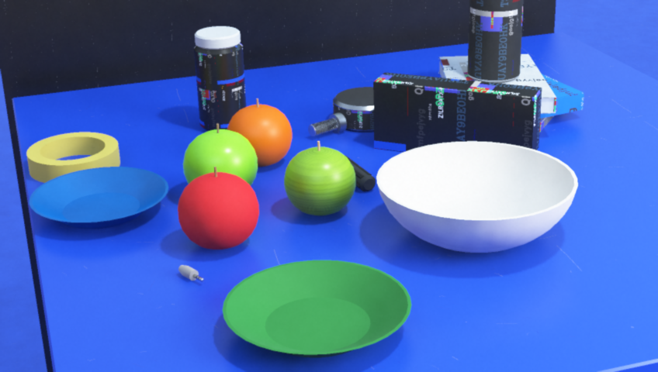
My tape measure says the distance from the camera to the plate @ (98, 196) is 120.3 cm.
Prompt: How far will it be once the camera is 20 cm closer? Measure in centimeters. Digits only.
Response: 100.3

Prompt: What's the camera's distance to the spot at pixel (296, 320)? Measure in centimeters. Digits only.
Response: 94.6

